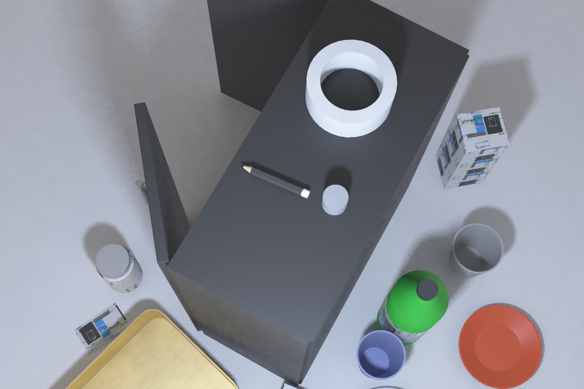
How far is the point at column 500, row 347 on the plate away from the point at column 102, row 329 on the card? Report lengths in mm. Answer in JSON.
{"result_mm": 704}
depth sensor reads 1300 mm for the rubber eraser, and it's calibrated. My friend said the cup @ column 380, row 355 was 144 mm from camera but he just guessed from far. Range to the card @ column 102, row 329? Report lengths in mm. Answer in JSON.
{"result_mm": 1658}
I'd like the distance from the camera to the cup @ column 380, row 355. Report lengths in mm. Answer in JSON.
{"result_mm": 1648}
